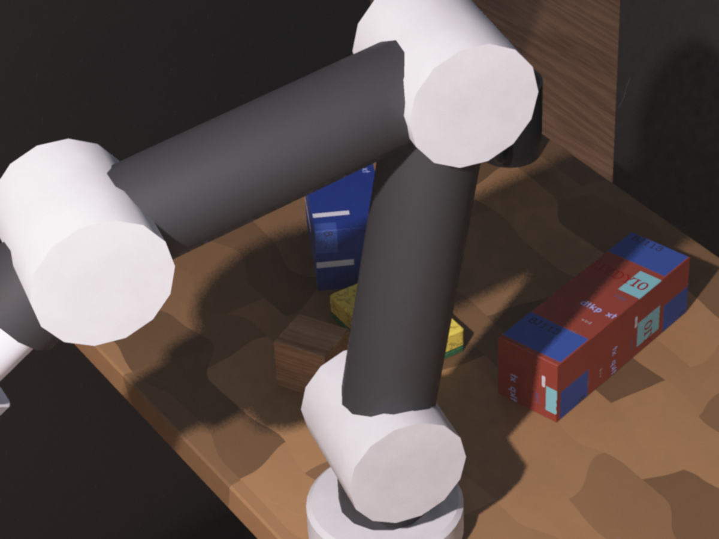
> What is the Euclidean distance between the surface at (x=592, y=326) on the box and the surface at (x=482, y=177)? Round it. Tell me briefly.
It's about 35 cm.
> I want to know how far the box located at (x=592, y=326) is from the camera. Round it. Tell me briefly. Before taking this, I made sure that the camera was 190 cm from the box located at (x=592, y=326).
190 cm, going by the figure you gave.
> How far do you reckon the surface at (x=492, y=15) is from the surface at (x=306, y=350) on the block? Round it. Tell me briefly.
212 cm
